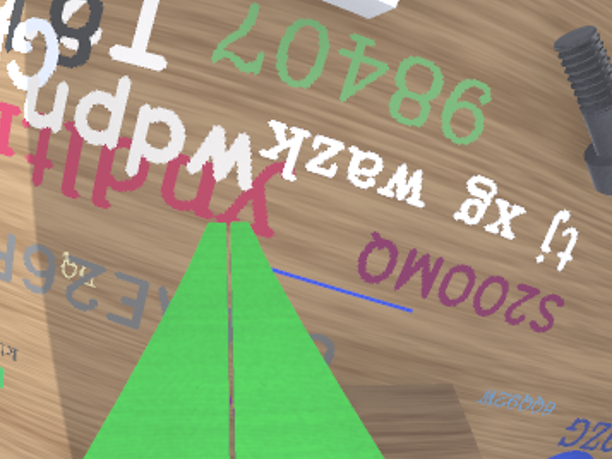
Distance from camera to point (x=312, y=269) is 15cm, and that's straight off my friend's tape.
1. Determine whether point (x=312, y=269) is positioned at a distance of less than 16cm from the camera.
Yes.
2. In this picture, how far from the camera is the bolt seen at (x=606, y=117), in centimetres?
12
